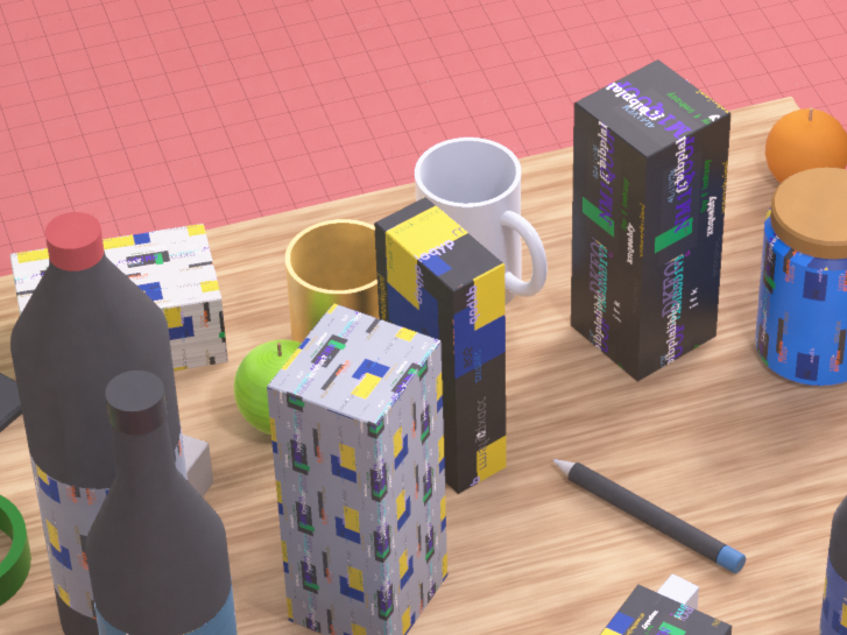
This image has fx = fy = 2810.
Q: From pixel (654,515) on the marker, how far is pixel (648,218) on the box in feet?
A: 0.6 feet
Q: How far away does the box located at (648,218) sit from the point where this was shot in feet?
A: 5.8 feet
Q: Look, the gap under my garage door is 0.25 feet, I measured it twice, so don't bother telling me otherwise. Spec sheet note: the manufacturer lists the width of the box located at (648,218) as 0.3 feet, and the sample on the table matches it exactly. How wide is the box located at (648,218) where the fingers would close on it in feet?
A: 0.3 feet
